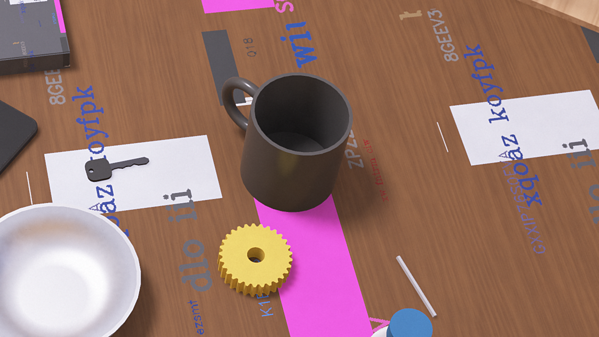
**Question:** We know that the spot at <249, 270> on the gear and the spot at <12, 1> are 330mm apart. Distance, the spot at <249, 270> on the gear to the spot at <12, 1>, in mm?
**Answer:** 330mm.

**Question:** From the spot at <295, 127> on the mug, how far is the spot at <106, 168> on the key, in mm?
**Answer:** Approx. 165mm.

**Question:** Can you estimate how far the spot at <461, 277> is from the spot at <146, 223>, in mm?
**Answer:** Approx. 262mm.

